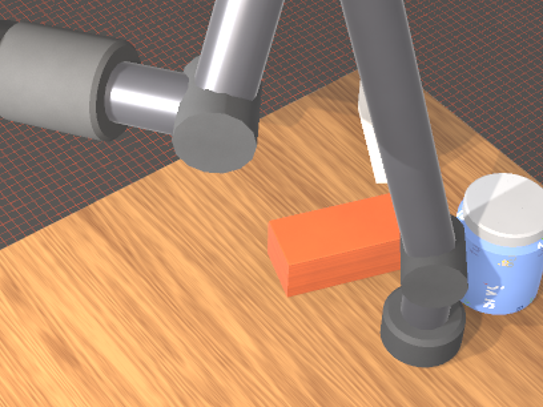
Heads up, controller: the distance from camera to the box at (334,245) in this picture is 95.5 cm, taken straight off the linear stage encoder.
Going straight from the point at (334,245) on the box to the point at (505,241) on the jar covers 12 cm.
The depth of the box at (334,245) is 95.5 cm.
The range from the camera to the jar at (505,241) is 90.5 cm.
